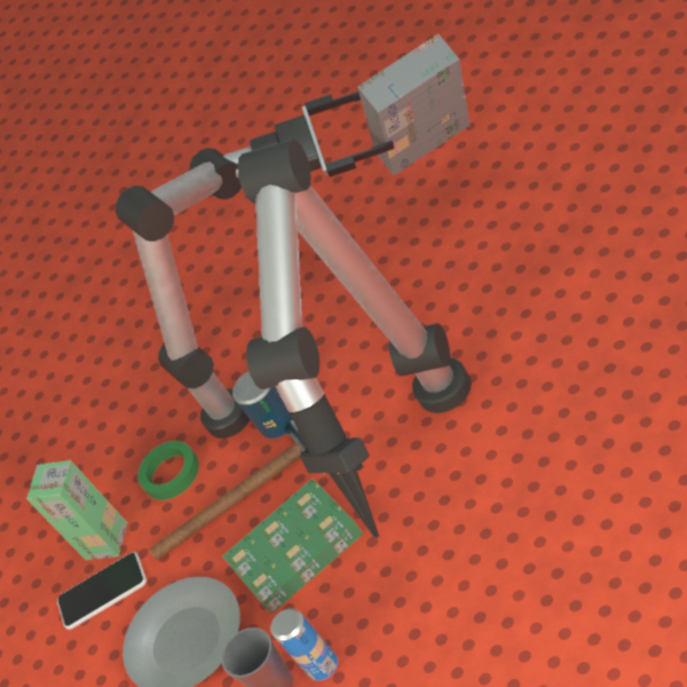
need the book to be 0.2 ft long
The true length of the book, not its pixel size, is 0.6 ft.
